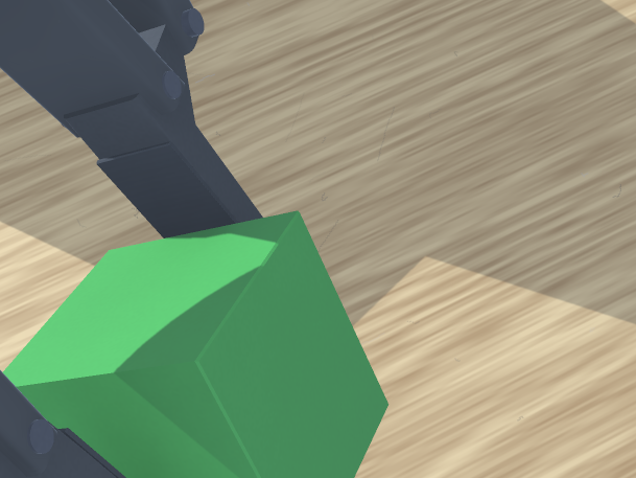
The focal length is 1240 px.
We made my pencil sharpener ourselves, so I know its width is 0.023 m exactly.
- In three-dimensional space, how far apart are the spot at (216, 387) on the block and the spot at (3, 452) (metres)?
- 0.034 m or so.
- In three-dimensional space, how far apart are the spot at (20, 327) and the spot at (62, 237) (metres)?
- Approximately 0.028 m.
